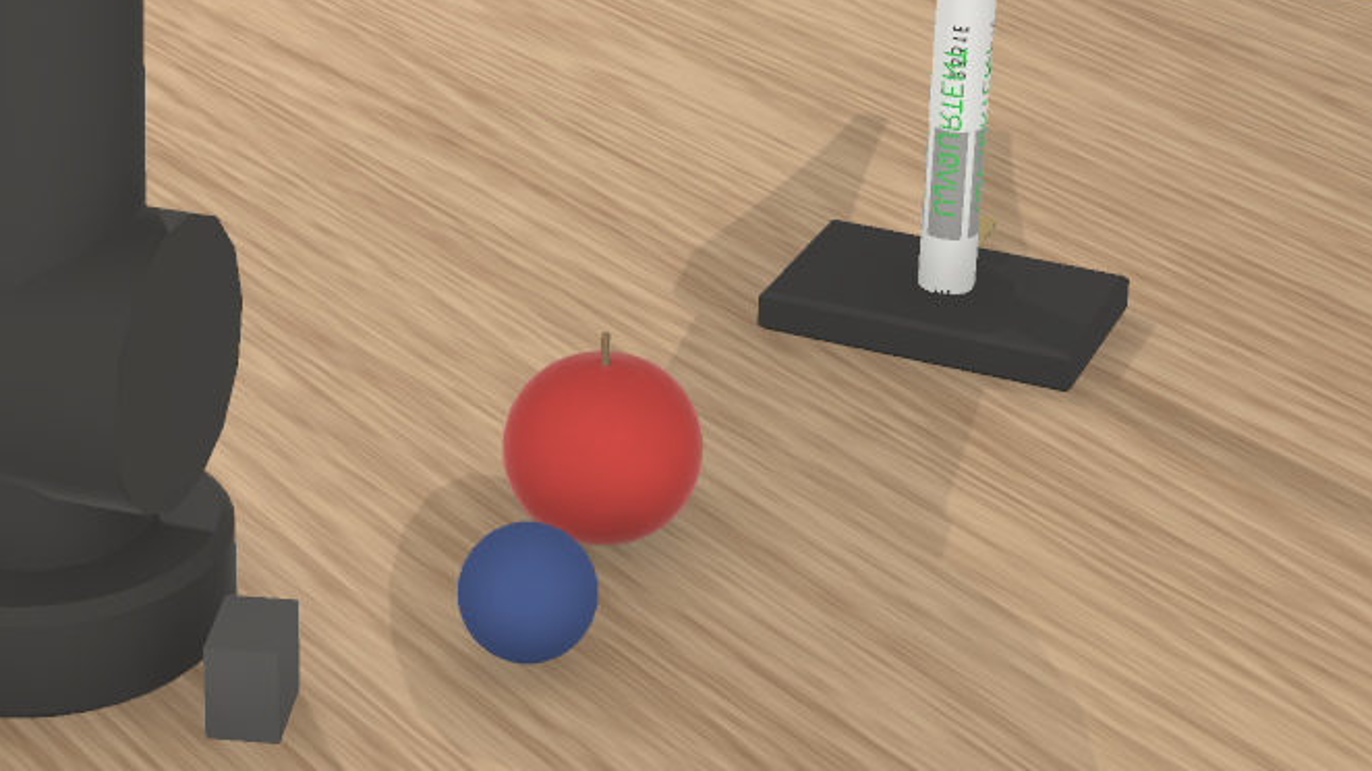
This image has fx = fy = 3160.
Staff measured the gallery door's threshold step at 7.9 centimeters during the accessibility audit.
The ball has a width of 3.8 centimeters.
